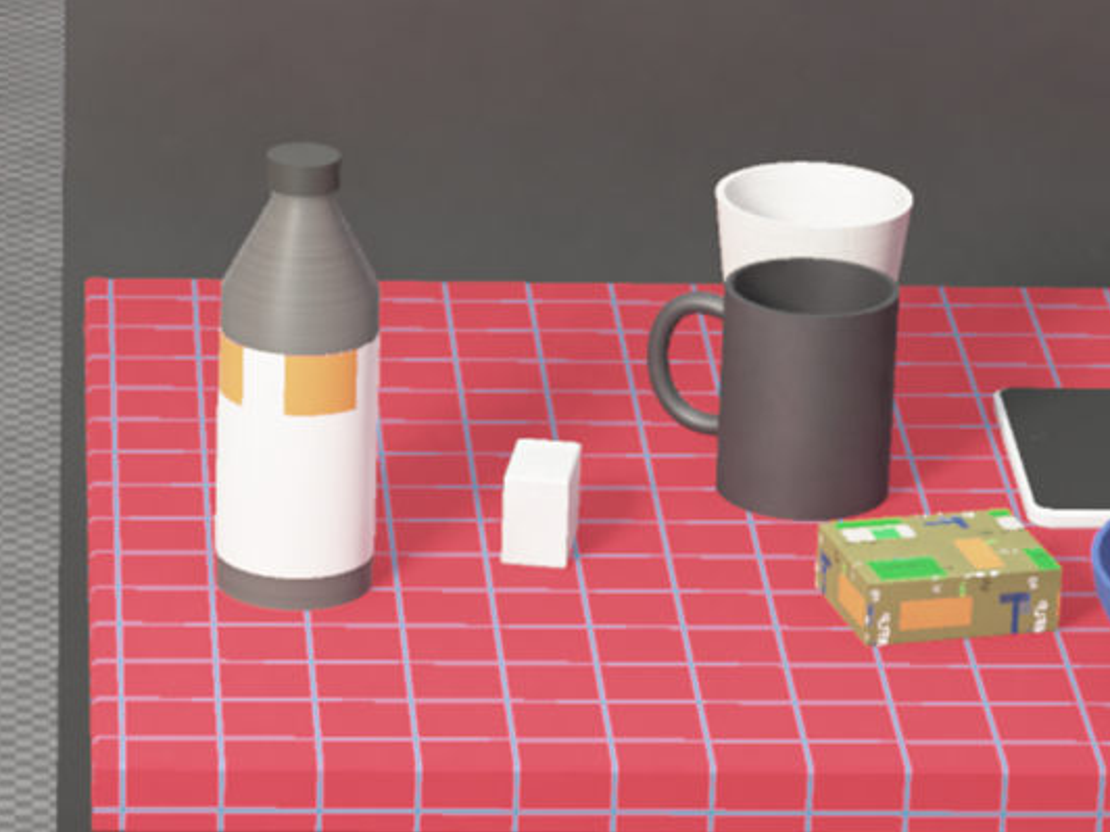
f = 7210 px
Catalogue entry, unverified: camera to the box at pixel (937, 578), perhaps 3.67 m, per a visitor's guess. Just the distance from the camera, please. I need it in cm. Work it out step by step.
Actual size ≈ 10.3 cm
Opposite edges: (816, 587), (1060, 567)
Size in pixels = sqrt((1060 - 816)^2 + (587 - 567)^2) = 245 px
Depth = focal length * actual size / size in pixels = 7210 * 10.3 / 245 = 303.1 cm
